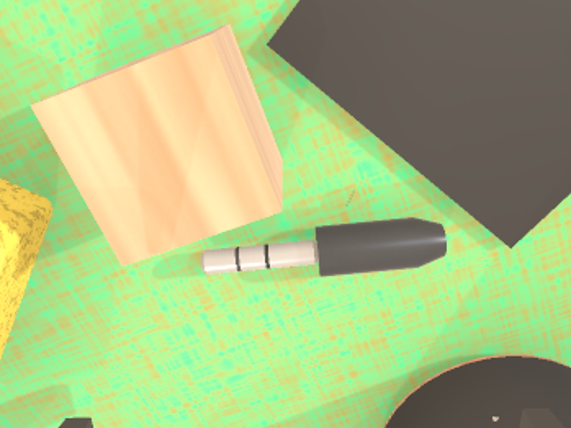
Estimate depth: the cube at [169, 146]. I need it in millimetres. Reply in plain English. The z-distance from the camera to the cube at [169, 146] is 95 millimeters.
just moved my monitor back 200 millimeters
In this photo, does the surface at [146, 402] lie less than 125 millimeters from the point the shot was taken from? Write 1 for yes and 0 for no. 0
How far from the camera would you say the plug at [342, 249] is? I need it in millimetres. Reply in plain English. Relative to the camera, the plug at [342, 249] sits at a depth of 128 millimeters.
